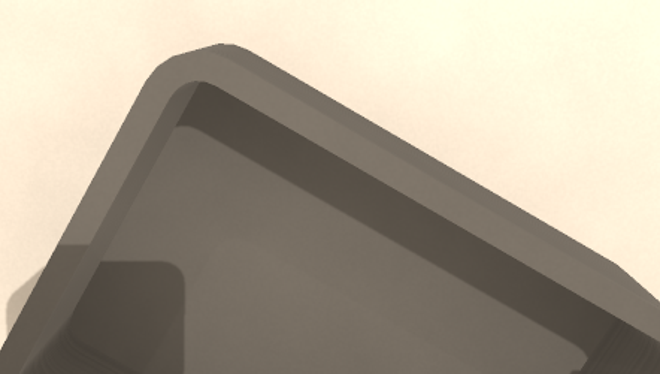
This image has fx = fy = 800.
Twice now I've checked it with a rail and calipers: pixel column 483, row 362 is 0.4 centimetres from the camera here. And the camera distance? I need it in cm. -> About 18.6 centimetres, going by the photo. Is 0.4 centimetres a typo?
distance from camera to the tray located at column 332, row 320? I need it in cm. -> ~18.4 centimetres
